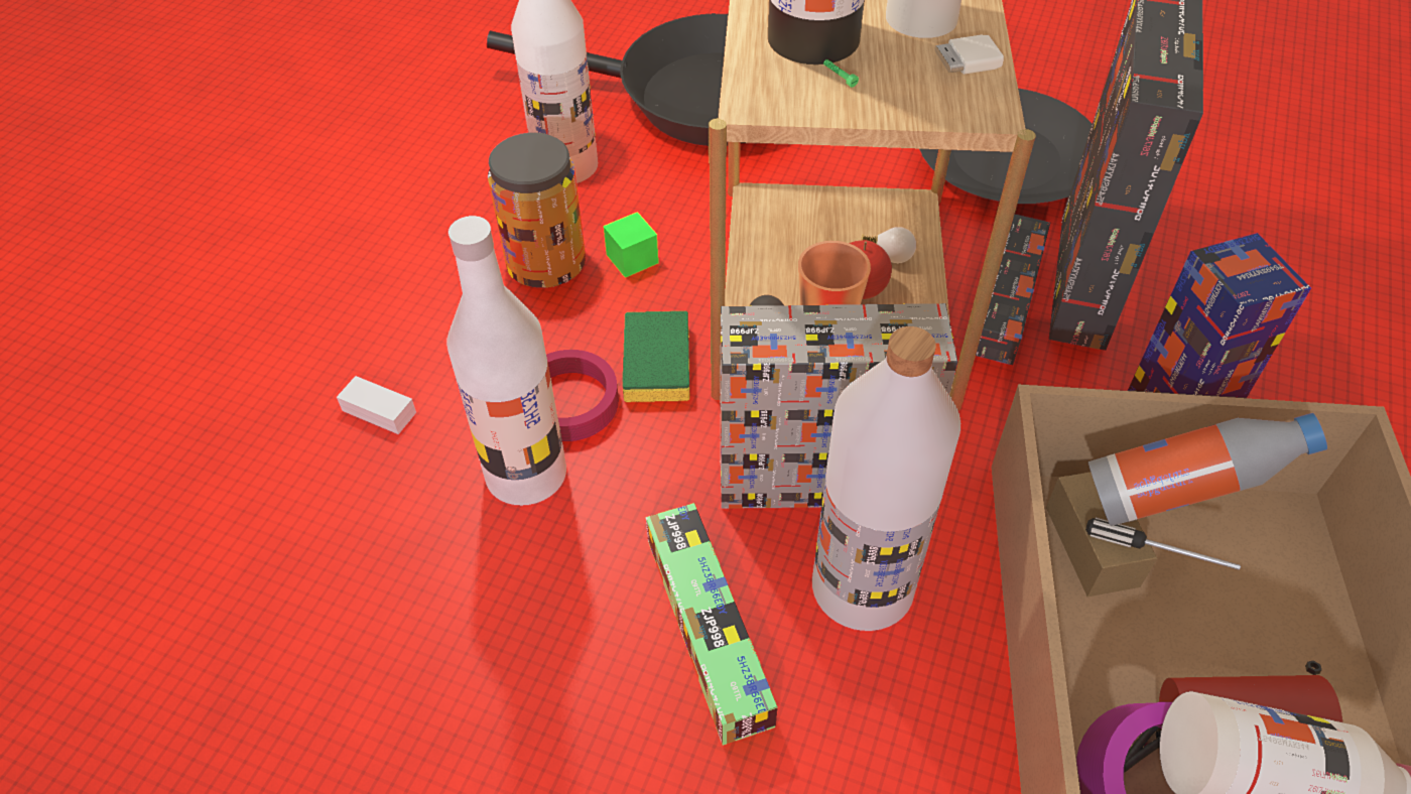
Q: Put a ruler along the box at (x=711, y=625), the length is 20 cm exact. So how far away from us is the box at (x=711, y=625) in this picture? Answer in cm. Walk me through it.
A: True size ~ 20.0 cm (from the question)
Opposite edges: (671, 510), (752, 733)
Size in pixels = sqrt((752 - 671)**2 + (733 - 510)**2) = 237 px
Focal length ~ 1100 px
Distance = focal length * true size / size in pixels = 1100 * 20.0 / 237 = 92.8 cm
